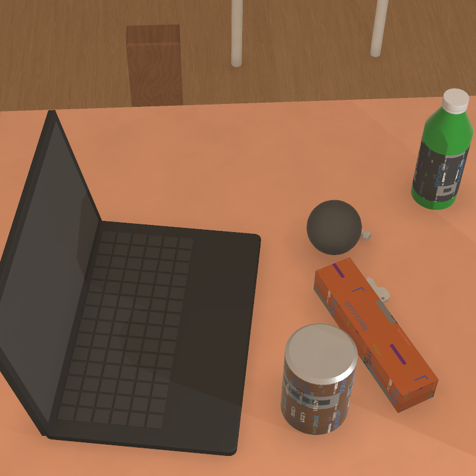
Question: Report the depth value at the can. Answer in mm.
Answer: 1008 millimeters

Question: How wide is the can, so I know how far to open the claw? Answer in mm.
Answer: 70 millimeters

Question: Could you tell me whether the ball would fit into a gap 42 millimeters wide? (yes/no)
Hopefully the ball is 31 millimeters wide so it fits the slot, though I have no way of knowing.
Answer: no

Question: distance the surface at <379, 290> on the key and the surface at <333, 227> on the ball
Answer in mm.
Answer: 93 millimeters

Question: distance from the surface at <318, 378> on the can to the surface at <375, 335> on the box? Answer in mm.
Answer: 145 millimeters

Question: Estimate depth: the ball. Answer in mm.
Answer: 1198 millimeters

